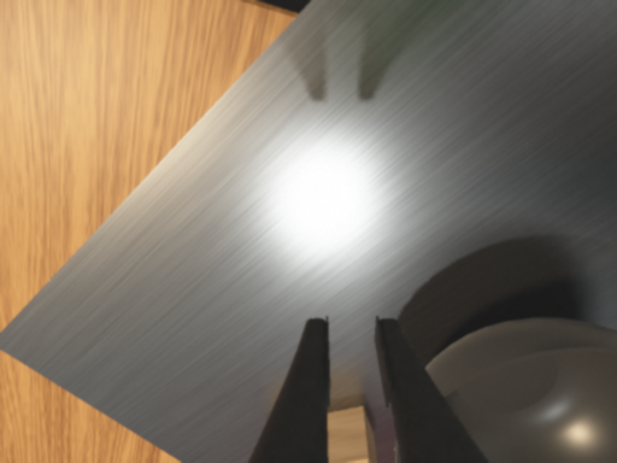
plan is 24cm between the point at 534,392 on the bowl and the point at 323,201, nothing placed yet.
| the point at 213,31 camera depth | 19.7cm |
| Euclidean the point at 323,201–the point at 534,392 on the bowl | 20.4cm |
